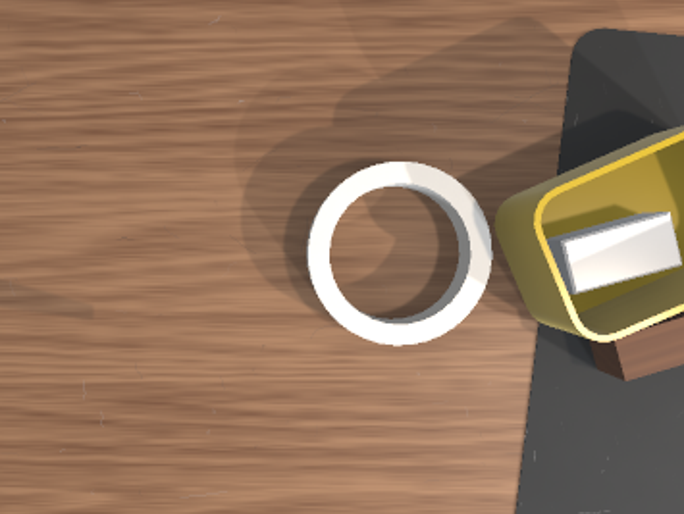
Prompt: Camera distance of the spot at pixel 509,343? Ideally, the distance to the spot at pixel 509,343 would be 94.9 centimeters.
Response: around 40.5 centimeters

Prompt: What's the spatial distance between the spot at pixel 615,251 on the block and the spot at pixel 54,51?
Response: around 32.3 centimeters

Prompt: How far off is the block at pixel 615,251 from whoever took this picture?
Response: around 37.1 centimeters

